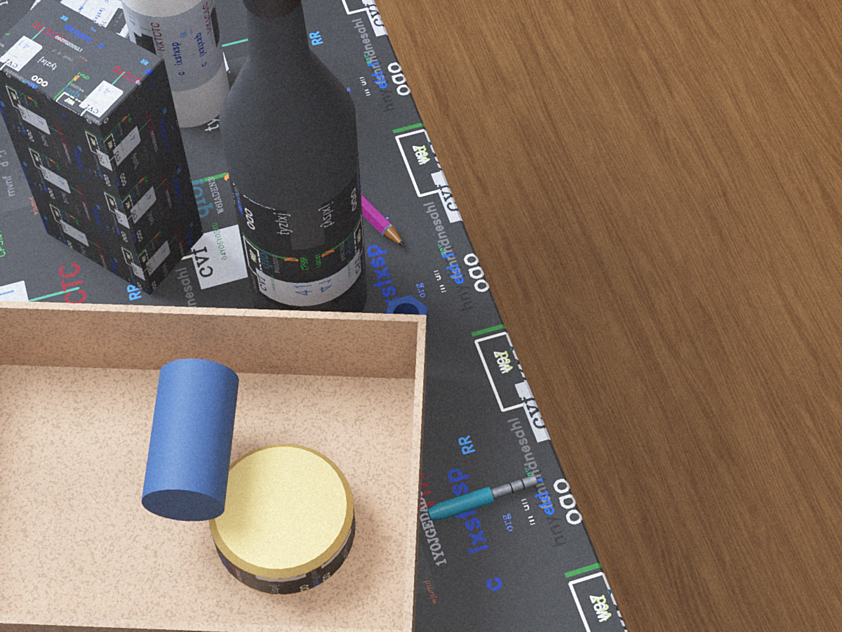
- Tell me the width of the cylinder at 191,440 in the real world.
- 4.6 cm
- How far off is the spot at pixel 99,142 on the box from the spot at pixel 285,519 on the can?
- 24.1 cm
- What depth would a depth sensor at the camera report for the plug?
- 92.4 cm
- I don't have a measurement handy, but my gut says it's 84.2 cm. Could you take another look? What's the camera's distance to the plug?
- 92.4 cm
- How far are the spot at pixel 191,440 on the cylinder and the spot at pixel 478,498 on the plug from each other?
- 17.9 cm
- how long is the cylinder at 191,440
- 9.4 cm
